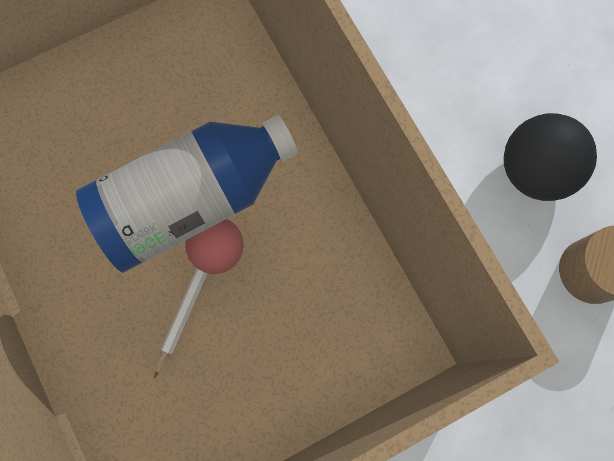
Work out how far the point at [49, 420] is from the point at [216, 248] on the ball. 173 millimetres
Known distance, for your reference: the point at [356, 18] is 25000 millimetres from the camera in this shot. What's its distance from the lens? It looks closer to 568 millimetres, so I'd double-check that 25000 millimetres.
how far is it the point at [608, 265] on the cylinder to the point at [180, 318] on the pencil 315 millimetres
